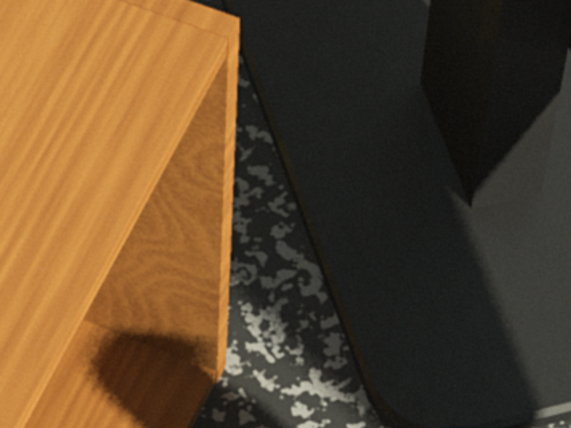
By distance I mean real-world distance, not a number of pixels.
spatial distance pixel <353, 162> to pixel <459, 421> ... 0.11 m
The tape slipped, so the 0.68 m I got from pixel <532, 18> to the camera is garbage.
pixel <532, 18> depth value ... 1 m
